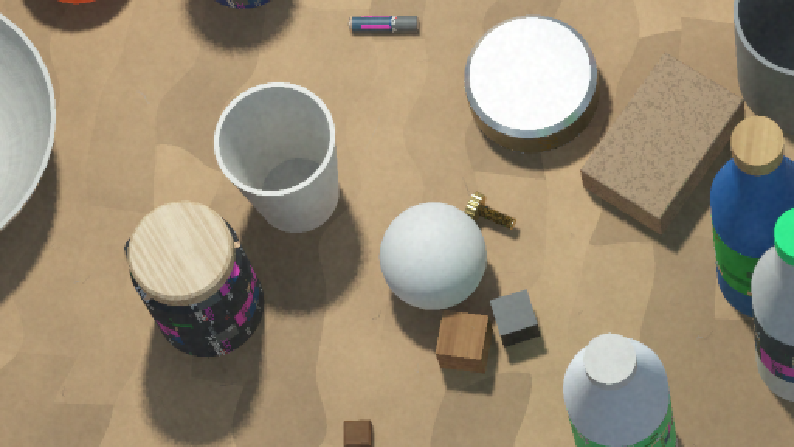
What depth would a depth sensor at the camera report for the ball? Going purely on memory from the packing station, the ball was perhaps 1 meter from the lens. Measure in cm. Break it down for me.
Physical size ≈ 6.5 cm
Edges: (380, 256), (486, 256)
Size in pixels = 486 − 380 = 106 px
Focal length ≈ 3300 px
Depth = focal length × physical size ÷ size in pixels = 3300 × 6.5 ÷ 106 = 202.4 cm
